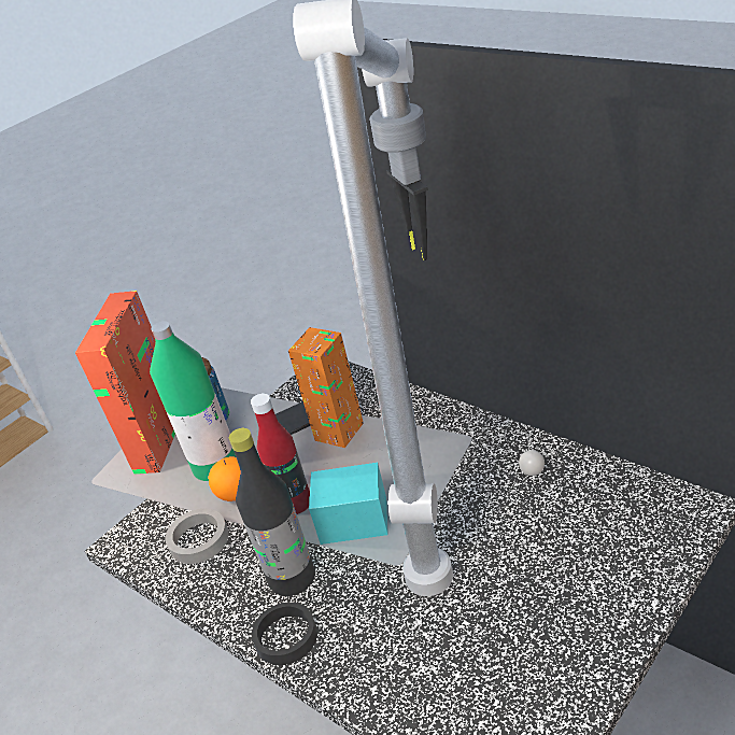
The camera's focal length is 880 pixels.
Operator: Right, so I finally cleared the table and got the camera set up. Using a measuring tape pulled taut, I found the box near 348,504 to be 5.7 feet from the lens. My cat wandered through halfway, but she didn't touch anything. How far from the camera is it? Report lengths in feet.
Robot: 5.7 feet
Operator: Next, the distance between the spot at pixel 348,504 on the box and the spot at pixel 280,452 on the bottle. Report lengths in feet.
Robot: approx. 0.6 feet
